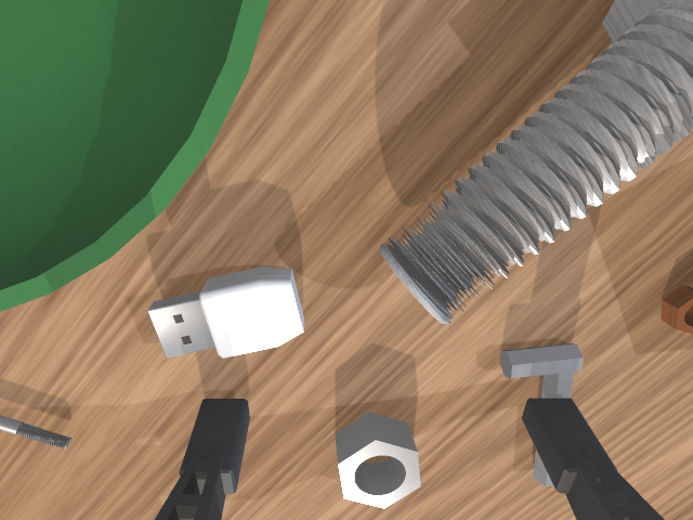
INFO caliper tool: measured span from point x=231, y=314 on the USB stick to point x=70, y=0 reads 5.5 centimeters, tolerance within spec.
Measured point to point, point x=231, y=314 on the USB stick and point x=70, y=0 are 5.5 centimeters apart.
